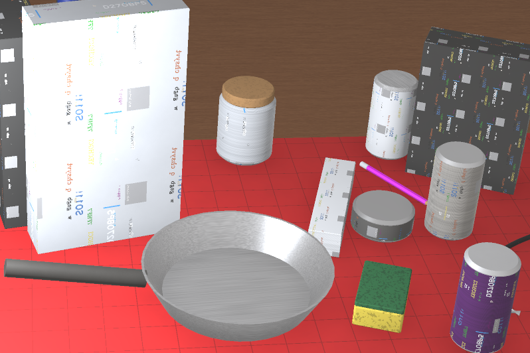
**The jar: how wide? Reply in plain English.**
Around 0.08 m, I'd say.

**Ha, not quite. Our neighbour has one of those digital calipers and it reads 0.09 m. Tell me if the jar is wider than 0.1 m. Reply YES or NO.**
NO

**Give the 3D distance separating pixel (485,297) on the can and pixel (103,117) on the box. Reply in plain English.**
Straight line: 0.57 m.

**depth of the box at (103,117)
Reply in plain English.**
It's 1.75 m away.

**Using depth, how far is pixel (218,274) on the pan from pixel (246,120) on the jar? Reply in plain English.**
It comes to 0.32 m.

